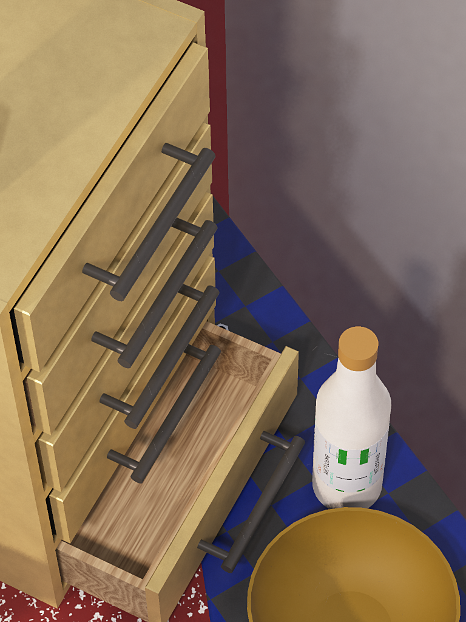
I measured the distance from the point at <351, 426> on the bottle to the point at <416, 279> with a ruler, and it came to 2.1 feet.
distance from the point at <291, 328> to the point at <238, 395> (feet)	0.3
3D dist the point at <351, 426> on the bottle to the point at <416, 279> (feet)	2.1
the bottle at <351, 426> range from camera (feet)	5.3
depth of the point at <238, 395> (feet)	5.8
